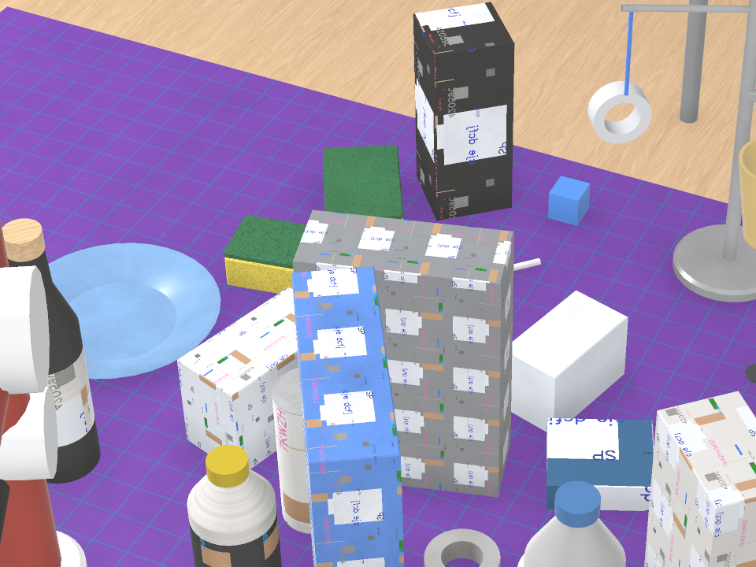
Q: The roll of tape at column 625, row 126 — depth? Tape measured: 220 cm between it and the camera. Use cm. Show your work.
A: Depth ≈ 220.0 cm (as stated)
There's nothing to calculate: the depth is 220.0 cm.
